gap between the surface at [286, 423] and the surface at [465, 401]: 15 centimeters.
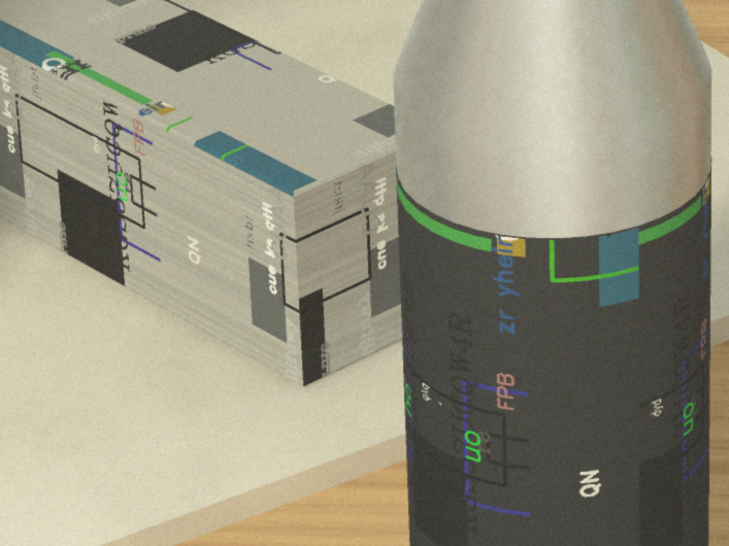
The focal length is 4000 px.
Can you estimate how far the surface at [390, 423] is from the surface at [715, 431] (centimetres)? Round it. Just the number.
8
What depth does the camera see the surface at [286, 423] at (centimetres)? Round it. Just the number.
101
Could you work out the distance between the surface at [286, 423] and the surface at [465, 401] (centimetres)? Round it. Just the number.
15
